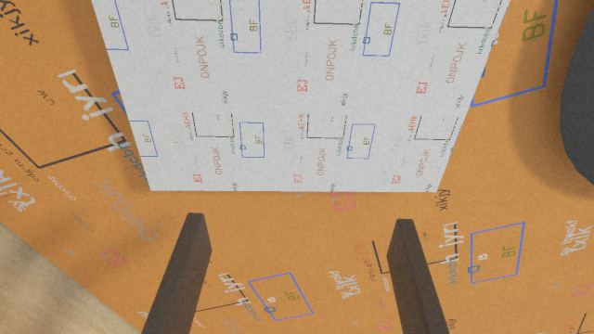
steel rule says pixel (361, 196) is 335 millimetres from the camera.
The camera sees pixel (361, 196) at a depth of 335 millimetres.
